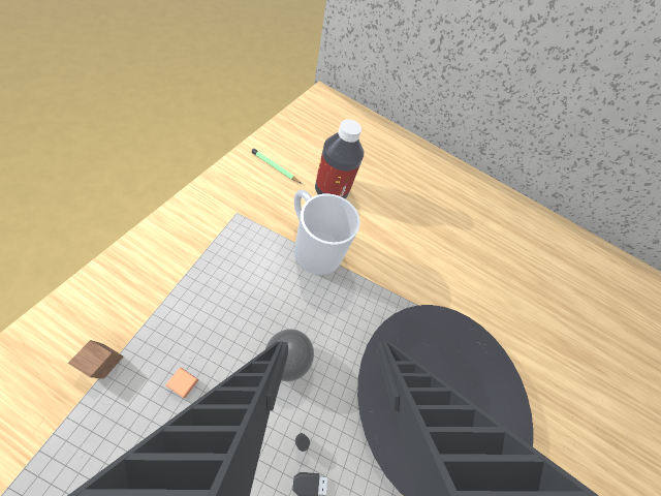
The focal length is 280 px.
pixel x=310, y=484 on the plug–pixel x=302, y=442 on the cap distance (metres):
0.041
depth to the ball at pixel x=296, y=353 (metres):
0.294
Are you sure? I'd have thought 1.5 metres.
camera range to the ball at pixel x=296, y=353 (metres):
0.294
